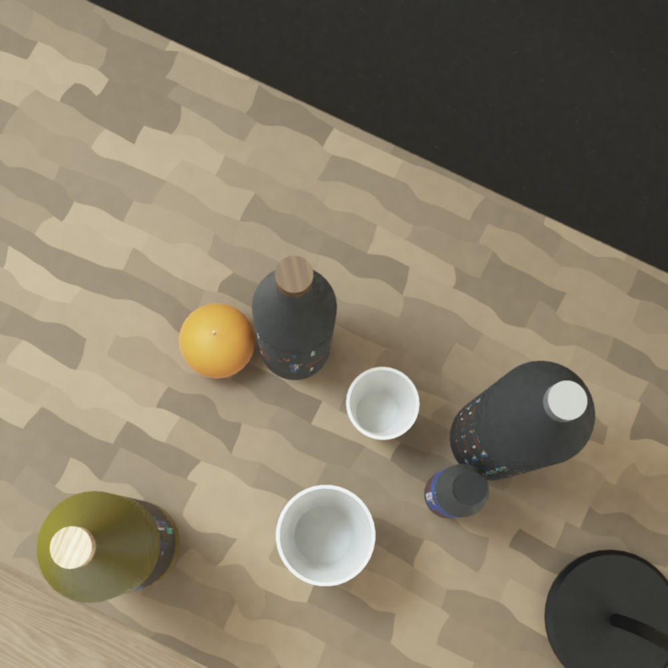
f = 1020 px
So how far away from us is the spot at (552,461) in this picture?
83.7 cm.
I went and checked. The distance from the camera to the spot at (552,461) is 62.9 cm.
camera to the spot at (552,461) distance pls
62.9 cm.
